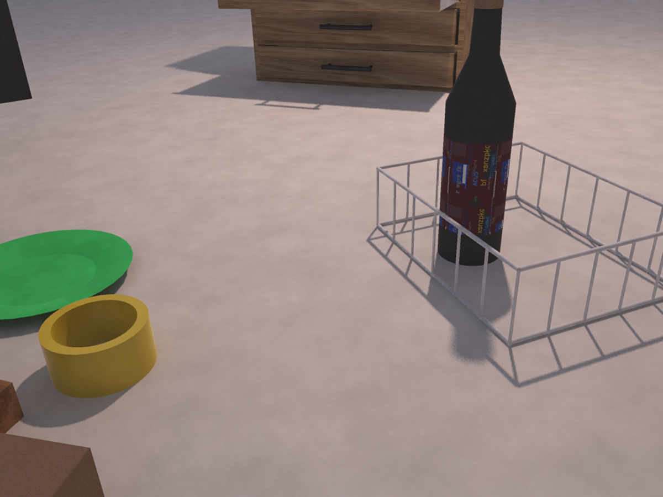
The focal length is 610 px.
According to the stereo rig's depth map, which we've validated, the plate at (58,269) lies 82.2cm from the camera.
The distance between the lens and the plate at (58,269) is 82.2cm.
